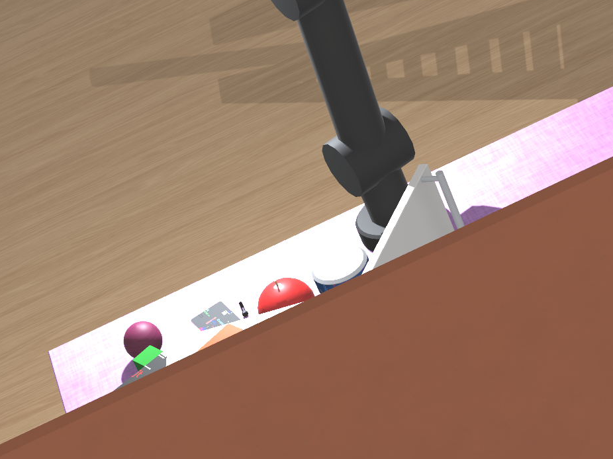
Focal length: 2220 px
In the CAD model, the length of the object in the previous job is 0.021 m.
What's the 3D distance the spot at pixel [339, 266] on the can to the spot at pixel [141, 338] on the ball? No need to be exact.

Approx. 0.3 m

